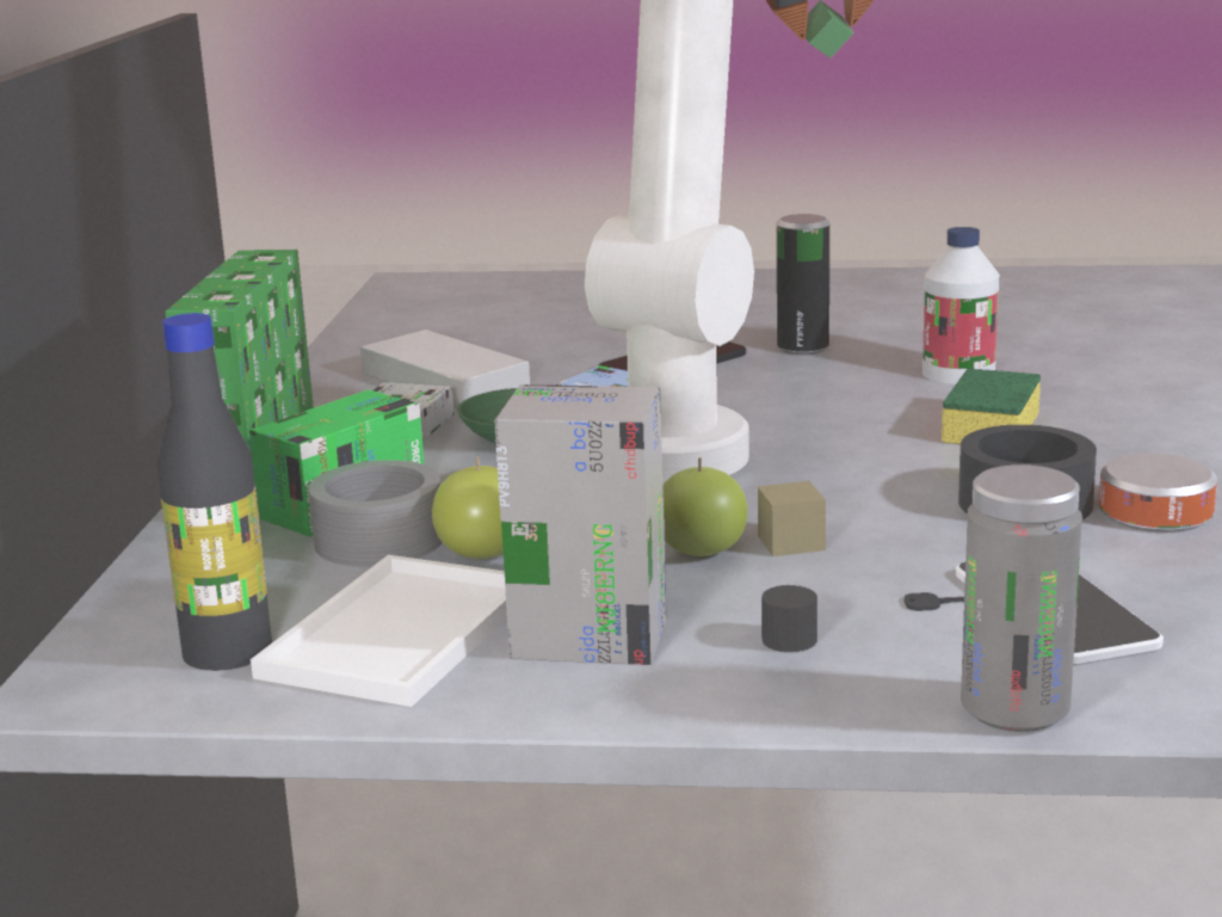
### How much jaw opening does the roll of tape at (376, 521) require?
90 mm

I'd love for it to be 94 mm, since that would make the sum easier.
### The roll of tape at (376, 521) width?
90 mm

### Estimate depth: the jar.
1014 mm

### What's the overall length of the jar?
156 mm

